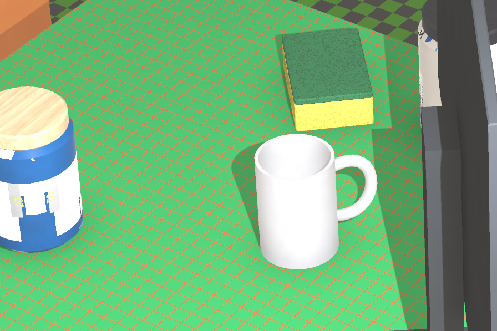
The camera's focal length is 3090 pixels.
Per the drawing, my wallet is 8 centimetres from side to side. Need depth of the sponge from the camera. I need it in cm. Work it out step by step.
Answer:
Real size ≈ 7.2 cm
Opposite edges: (287, 83), (368, 75)
Apparent size = √((368 - 287)² + (83 - 75)²) = 81 px
Distance from the camera = focal length · real size / apparent size = 3090 · 7.2 / 81 = 274.7 cm
